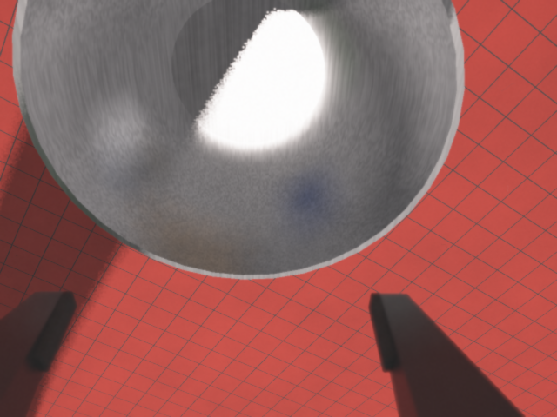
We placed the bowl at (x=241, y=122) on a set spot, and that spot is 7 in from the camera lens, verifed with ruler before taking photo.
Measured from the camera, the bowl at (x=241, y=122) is 7 in away.
